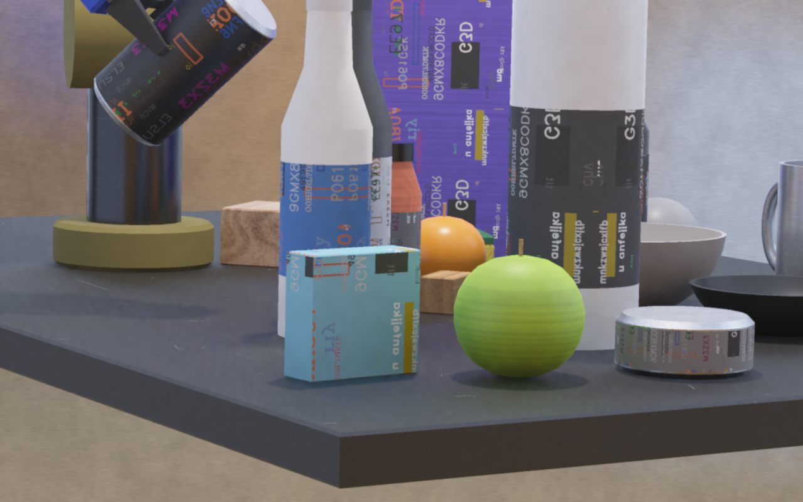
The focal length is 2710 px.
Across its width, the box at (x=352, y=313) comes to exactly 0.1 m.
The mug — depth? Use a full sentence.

The distance from the camera to the mug is 2.33 m.

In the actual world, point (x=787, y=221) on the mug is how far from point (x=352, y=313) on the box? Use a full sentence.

Point (x=787, y=221) on the mug and point (x=352, y=313) on the box are 0.55 m apart.

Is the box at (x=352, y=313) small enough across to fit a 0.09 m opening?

nope

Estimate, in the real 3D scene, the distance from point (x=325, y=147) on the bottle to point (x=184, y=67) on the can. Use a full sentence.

The distance from point (x=325, y=147) on the bottle to point (x=184, y=67) on the can is 0.19 m.

